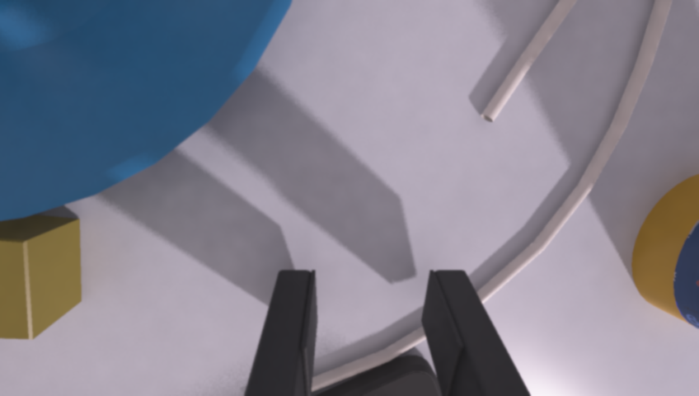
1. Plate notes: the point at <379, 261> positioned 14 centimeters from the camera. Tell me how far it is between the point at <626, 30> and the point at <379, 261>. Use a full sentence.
In the real scene, the point at <626, 30> and the point at <379, 261> are separated by 14.8 centimeters, point to point.
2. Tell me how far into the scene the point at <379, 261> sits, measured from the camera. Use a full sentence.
Relative to the camera, the point at <379, 261> sits at a depth of 14 centimeters.
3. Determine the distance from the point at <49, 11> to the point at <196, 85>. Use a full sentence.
In the real scene, the point at <49, 11> and the point at <196, 85> are separated by 5.7 centimeters, point to point.
